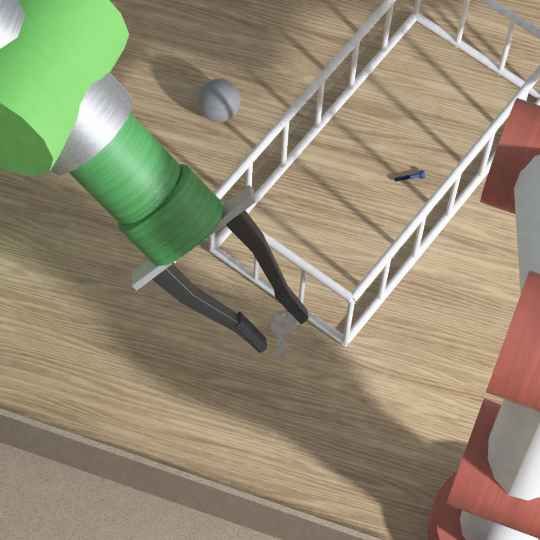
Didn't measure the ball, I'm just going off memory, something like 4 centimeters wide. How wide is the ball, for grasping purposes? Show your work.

Distance ≈ 170.0 cm
Endpoints: (197, 100), (240, 100)
Apparent span = 240 - 197 = 43 px
Focal length ≈ 1880 px
Actual span = distance × apparent span / focal length = 170.0 × 43 / 1880 = 3.9 cm
